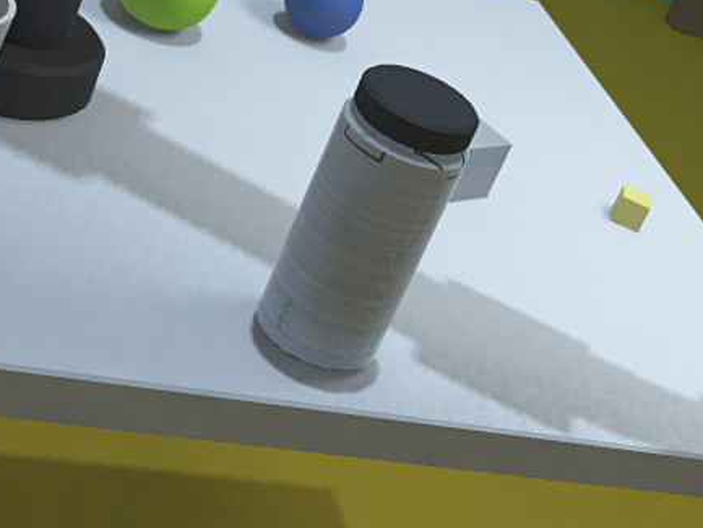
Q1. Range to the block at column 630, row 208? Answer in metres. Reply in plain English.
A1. The block at column 630, row 208 sits about 1.072 m away.

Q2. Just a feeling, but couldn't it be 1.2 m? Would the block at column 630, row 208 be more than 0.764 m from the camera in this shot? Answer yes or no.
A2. Yes

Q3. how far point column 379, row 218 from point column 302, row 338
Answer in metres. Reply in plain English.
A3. roughly 0.078 m

